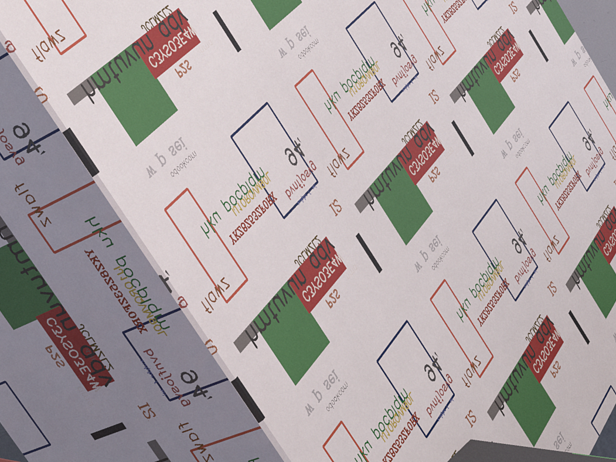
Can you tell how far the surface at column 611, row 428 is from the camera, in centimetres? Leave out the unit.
45.6
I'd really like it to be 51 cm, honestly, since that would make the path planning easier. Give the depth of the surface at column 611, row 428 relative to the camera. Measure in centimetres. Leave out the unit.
45.6
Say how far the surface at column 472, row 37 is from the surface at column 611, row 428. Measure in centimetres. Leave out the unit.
11.7
